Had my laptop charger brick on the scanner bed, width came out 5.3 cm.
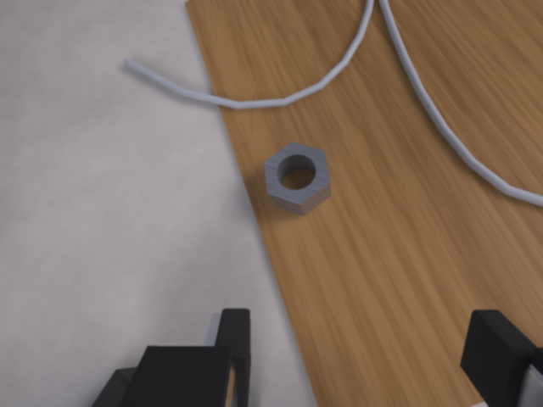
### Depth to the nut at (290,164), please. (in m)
Relative to the camera, the nut at (290,164) sits at a depth of 0.186 m.

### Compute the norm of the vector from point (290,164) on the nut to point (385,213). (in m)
The Euclidean distance from point (290,164) on the nut to point (385,213) measures 0.056 m.

